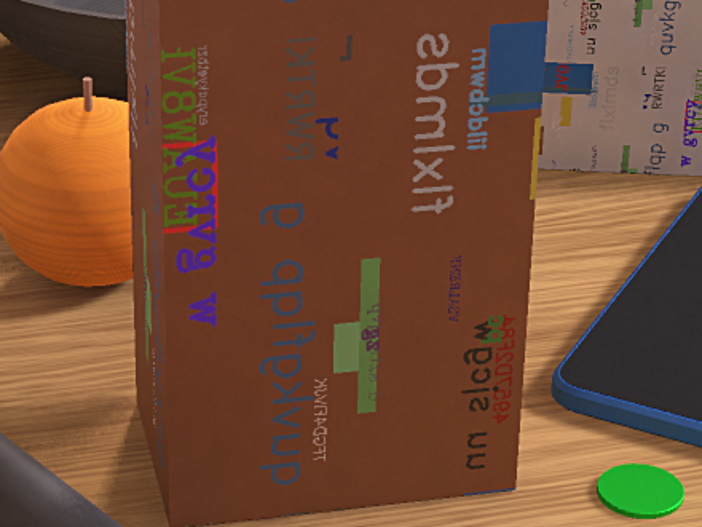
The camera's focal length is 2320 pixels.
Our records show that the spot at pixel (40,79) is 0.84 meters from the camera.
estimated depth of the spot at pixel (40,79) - 0.84 meters
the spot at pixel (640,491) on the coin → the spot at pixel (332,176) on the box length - 0.129 meters
